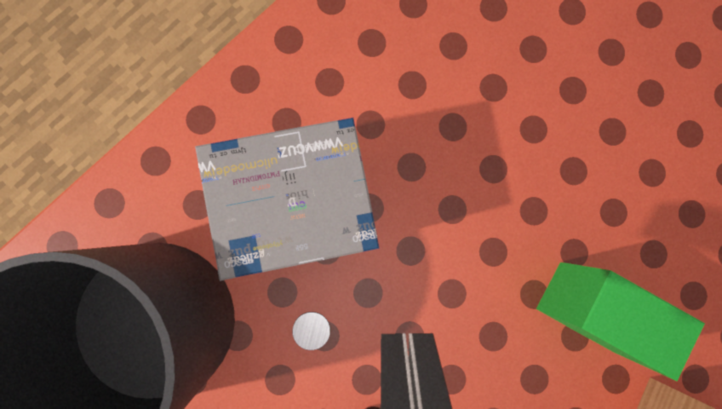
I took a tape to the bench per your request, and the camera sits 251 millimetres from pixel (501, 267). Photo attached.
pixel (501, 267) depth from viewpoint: 251 millimetres
